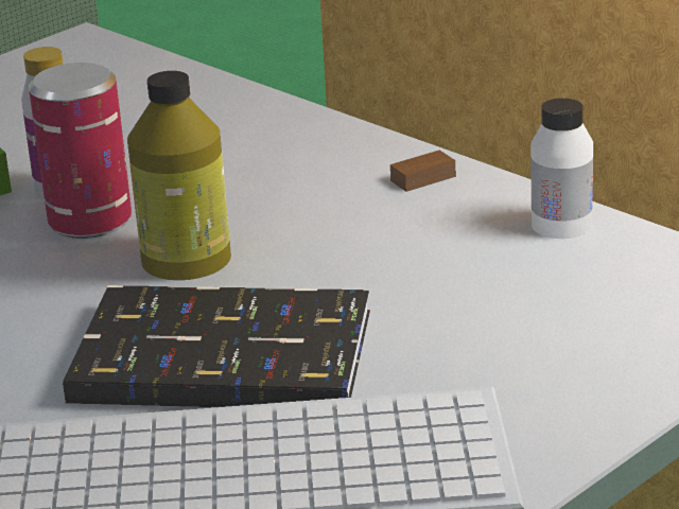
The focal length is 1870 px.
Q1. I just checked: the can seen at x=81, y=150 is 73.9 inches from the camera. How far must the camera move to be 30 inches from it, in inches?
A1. It works out to 43.9 inches.

